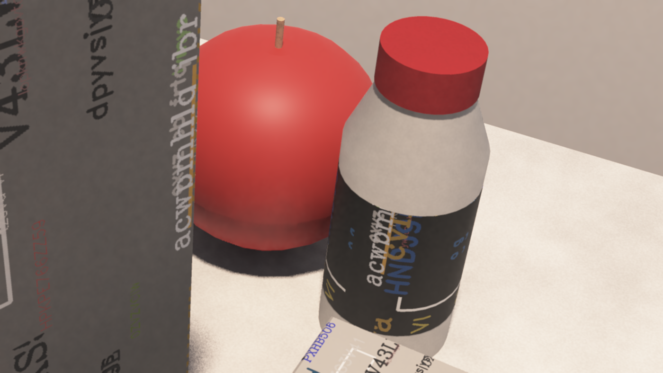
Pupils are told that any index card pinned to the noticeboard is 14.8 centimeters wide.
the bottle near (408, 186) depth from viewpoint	31.4 centimeters
